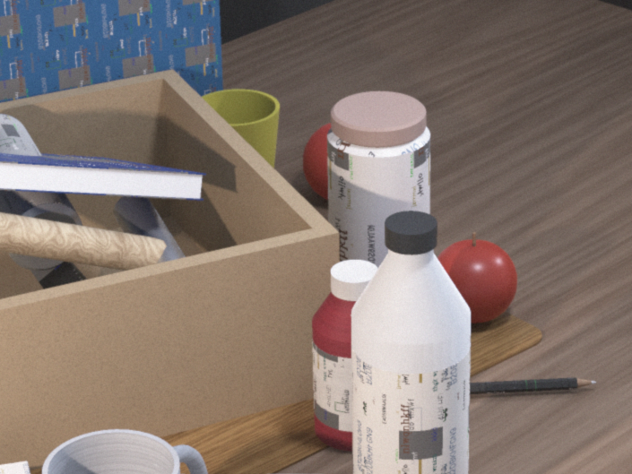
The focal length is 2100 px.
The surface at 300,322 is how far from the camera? Approximately 137.5cm.
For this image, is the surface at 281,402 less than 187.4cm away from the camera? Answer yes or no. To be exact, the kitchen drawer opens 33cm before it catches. Yes.
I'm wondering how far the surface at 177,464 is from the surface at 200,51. Approximately 53.6cm.
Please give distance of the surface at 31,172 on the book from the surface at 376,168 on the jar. Approximately 25.5cm.
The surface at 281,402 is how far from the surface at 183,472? Approximately 9.8cm.
